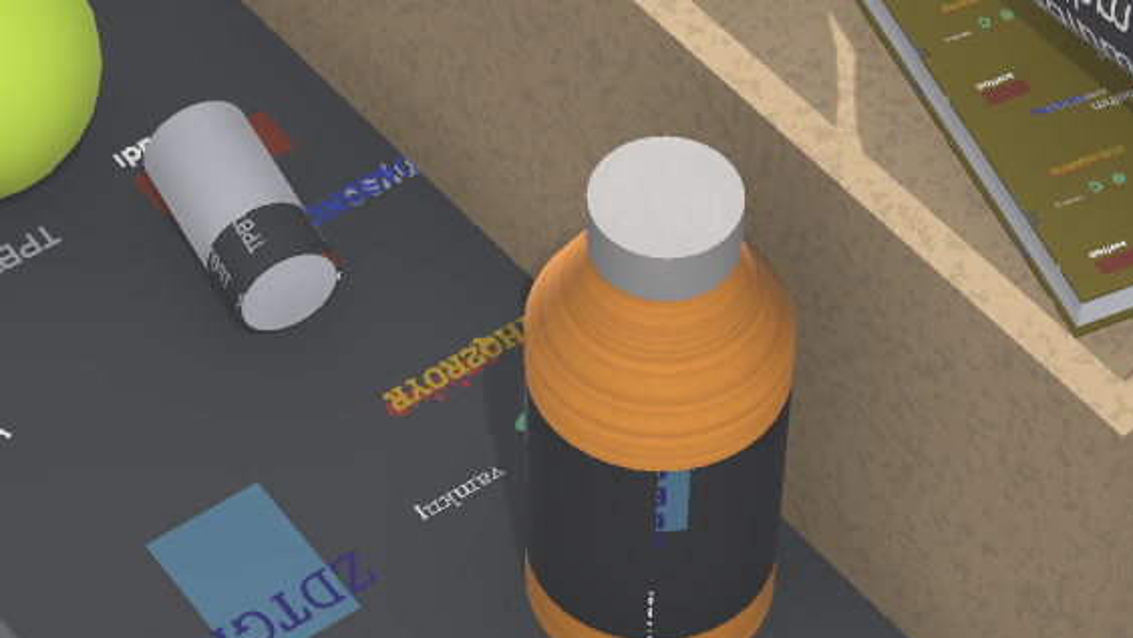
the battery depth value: 845 mm
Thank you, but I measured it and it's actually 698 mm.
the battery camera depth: 698 mm
